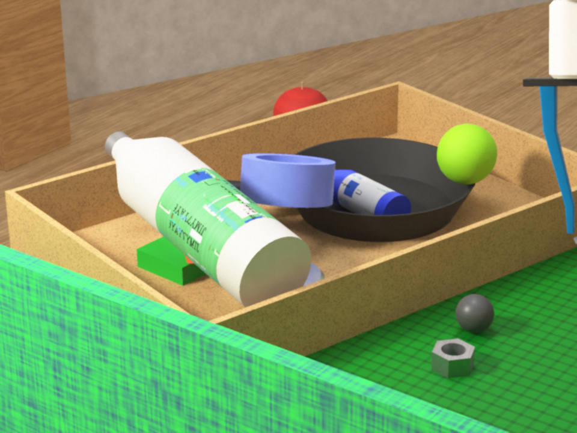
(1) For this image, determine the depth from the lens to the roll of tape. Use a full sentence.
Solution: The roll of tape sits 1.54m from the camera.
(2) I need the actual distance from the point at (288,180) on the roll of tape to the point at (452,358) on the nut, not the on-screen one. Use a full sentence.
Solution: A string stretched from the point at (288,180) on the roll of tape to the point at (452,358) on the nut would measure 0.3m.
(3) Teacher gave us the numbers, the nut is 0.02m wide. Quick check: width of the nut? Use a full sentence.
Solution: The nut measures 0.02m across.
